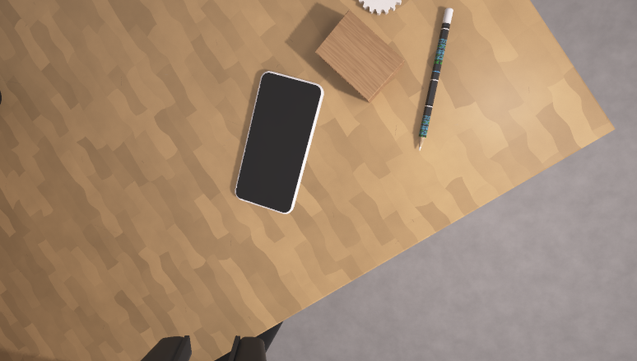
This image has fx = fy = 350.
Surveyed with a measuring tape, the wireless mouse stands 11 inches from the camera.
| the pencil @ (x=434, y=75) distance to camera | 14.6 inches. |
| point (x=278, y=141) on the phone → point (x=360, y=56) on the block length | 5.2 inches. |
